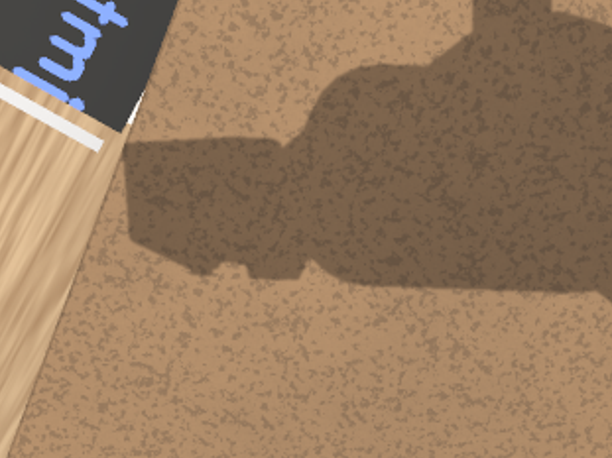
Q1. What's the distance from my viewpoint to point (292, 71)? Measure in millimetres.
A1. about 194 mm

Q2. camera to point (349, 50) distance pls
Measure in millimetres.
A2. about 191 mm

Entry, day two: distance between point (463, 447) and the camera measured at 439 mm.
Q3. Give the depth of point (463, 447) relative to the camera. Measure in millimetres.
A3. 439 mm

